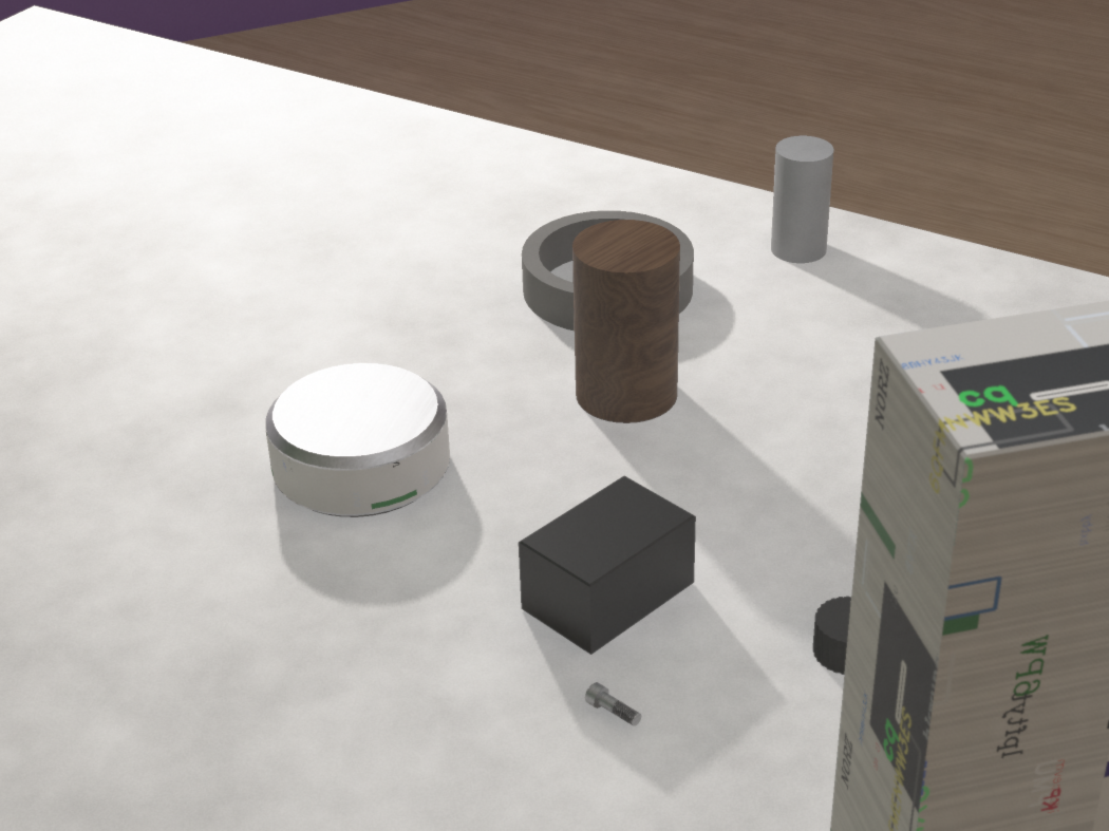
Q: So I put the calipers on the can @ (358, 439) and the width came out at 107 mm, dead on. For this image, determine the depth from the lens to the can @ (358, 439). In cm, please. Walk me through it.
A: True size: about 10.7 cm (your figure)
Edges: (268, 449), (448, 431)
Size in the image = sqrt((448 - 268)^2 + (449 - 431)^2) = 181 px
Focal length: about 1800 px
Depth = focal length * true size / size in the image = 1800 * 10.7 / 181 = 106.4 cm
